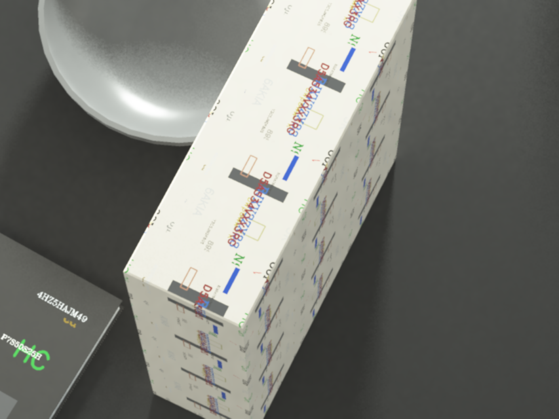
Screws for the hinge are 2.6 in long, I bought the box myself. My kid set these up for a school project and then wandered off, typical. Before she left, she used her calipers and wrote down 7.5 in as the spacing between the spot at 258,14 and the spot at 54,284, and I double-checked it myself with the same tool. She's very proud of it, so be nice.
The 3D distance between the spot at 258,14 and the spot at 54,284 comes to 7.5 in.
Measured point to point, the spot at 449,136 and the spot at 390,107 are 4.9 in apart.
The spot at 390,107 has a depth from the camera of 39.4 in.
